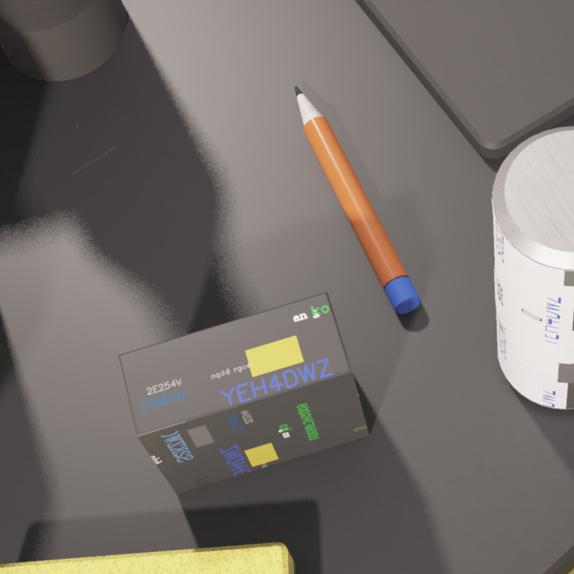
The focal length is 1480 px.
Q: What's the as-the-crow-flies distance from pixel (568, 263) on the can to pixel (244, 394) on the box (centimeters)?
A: 13.1 centimeters.
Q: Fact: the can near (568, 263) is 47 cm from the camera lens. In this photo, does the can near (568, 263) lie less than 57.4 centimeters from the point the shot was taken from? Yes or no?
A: Yes.
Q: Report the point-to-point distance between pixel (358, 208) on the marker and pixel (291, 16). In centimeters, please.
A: 11.4 centimeters.
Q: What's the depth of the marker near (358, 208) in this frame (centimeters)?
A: 62.6 centimeters.
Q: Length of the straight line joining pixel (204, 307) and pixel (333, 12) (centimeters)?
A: 15.7 centimeters.
